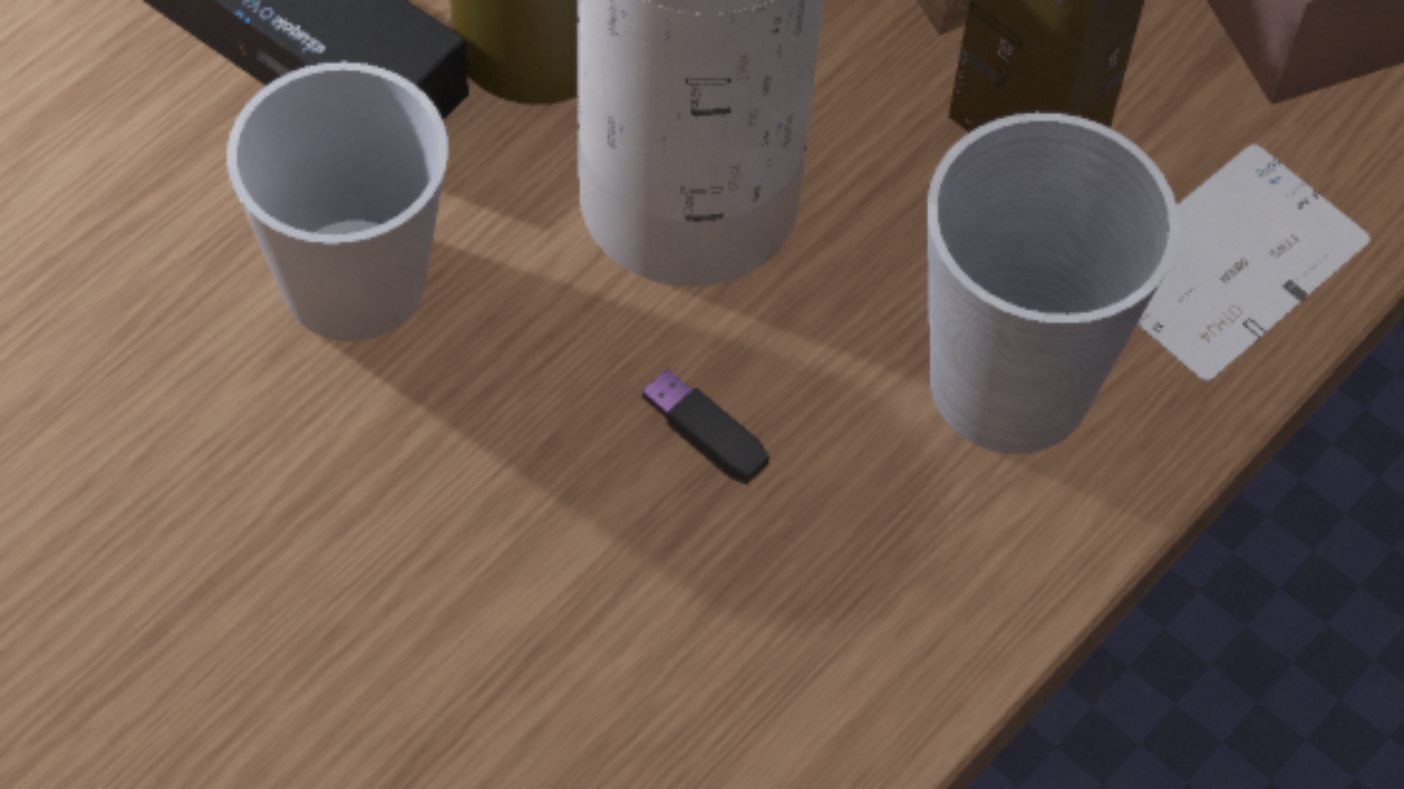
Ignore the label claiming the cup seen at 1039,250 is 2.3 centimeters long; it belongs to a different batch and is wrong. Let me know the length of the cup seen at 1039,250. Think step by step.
Distance from the camera ≈ 89.3 cm
Edges: (1053, 114), (1053, 444)
Size in pixels = 444 − 114 = 330 px
Focal length ≈ 2840 px
Actual size = distance from the camera × size in pixels / focal length = 89.3 × 330 / 2840 = 10.4 cm
